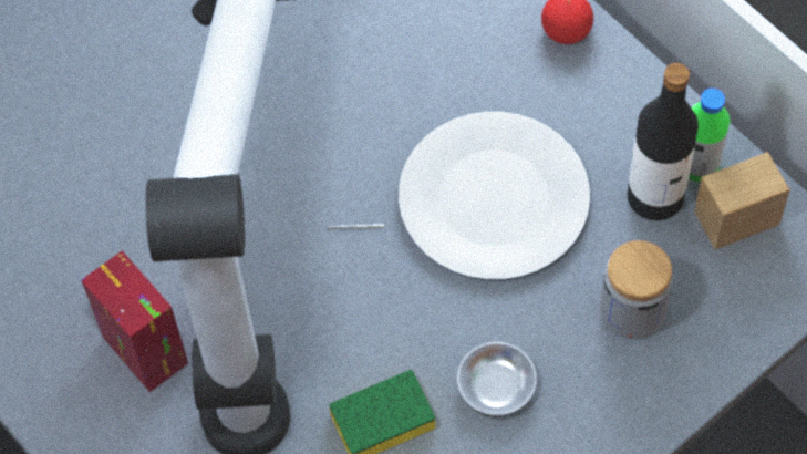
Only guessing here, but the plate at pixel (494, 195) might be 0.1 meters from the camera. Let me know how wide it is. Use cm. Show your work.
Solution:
Depth ≈ 258.5 cm
Endpoints: (399, 195), (589, 195)
Span in the image = 589 − 399 = 190 px
Focal length ≈ 1960 px
Actual span = depth × span in the image ÷ focal length = 258.5 × 190 ÷ 1960 = 25.1 cm
